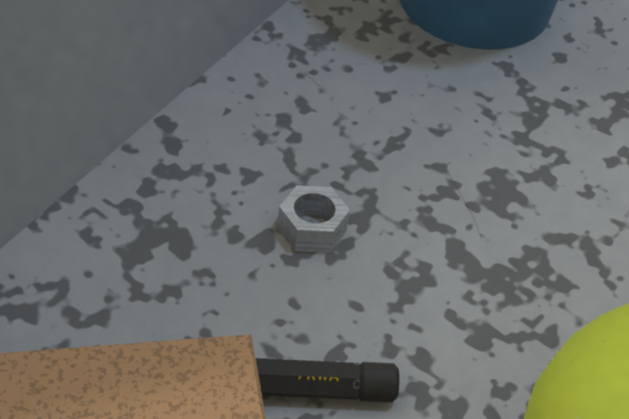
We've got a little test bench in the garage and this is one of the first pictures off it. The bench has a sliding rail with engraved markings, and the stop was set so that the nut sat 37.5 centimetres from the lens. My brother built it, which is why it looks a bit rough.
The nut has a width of 1.8 centimetres.
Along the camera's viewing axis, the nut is 37.5 centimetres out.
